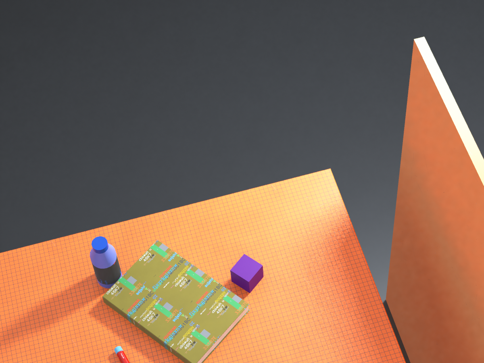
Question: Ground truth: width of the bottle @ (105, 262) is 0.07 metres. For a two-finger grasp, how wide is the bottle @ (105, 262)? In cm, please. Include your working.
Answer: Actual span ~ 7.0 cm, as given
No estimate is needed, so the answer is 7.0 cm.
